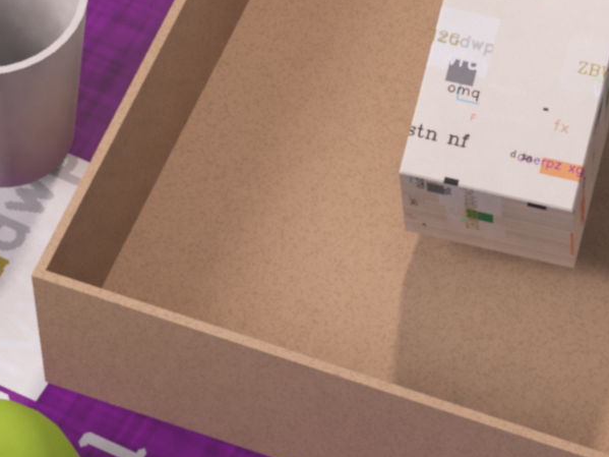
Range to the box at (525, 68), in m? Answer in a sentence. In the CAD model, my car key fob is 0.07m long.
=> I'd say 2.24m.
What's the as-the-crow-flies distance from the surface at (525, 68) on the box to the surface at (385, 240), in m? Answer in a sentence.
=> They're about 0.12m apart.
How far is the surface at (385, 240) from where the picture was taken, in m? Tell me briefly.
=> About 2.32m from the camera.
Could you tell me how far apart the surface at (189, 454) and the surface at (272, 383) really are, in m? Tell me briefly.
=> Close to 0.06m.
